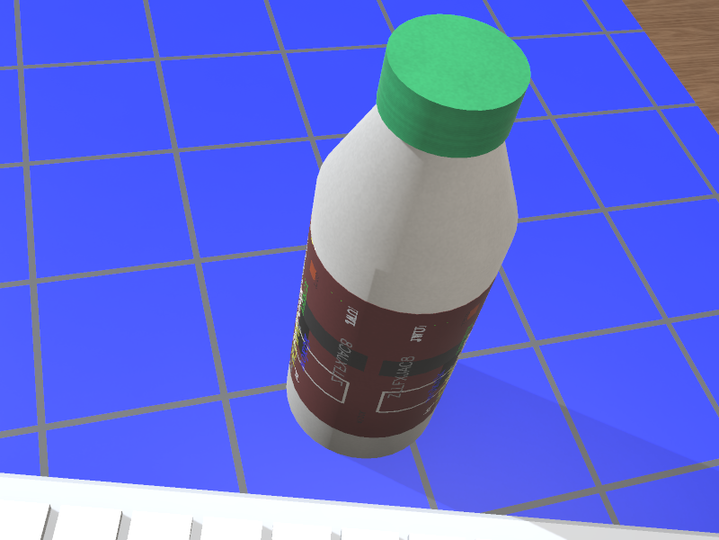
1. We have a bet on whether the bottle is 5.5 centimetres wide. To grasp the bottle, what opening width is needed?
Something like 4.7 centimetres.
